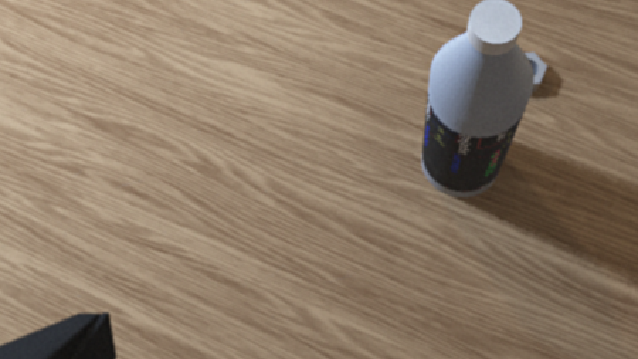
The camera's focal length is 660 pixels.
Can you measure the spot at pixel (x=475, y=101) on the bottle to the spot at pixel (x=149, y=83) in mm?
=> 345mm
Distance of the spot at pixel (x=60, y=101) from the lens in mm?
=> 637mm
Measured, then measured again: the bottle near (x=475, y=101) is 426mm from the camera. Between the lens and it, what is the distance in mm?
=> 426mm
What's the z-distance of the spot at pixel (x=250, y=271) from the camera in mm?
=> 584mm
